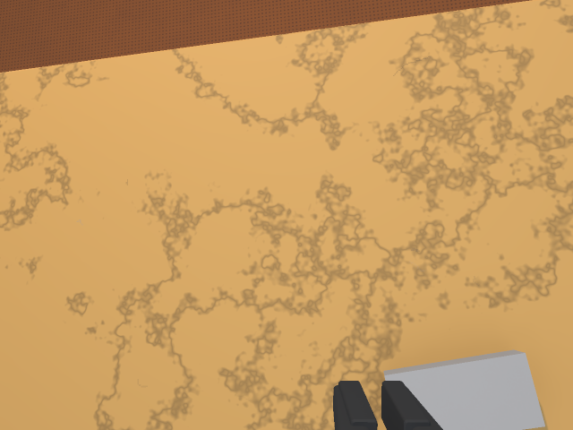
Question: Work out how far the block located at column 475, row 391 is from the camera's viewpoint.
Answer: 19.1 centimeters

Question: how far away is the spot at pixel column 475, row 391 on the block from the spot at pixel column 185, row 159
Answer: 16.9 centimeters

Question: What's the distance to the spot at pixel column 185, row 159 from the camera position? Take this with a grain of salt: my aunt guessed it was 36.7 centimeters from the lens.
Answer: 25 centimeters

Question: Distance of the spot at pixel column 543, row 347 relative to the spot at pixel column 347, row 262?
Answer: 8.8 centimeters

